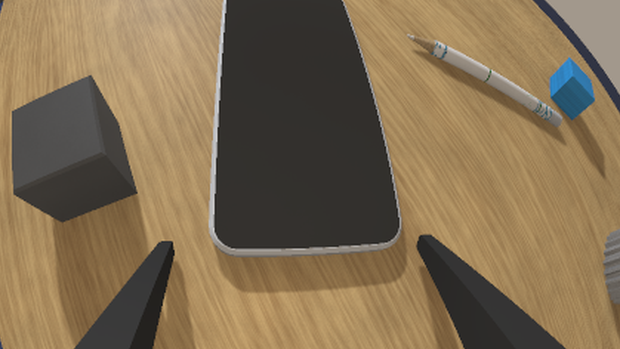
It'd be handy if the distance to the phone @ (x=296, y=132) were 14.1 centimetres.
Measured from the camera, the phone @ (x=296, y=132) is 12.8 centimetres away.
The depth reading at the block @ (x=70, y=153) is 7.5 centimetres.
